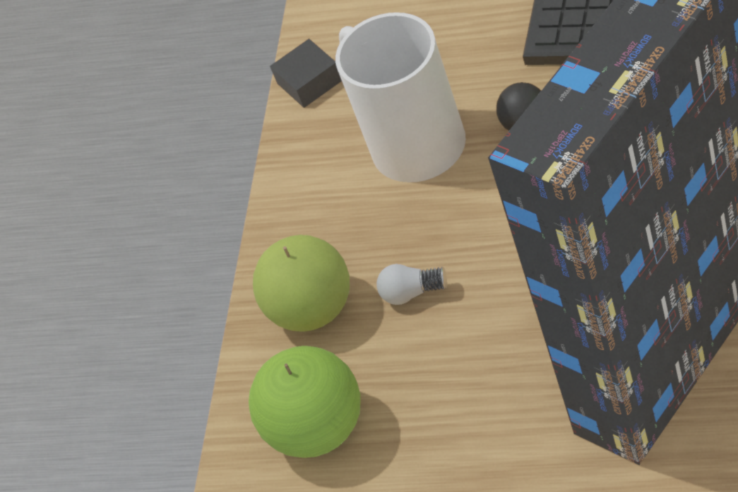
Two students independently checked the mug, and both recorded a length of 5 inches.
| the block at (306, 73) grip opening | 2 inches |
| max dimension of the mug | 5 inches |
